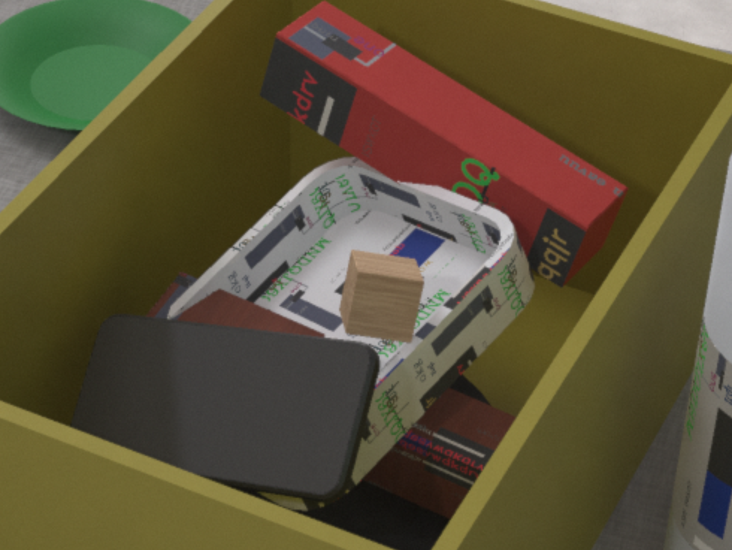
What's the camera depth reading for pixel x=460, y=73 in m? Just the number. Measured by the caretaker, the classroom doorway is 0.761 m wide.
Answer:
1.154
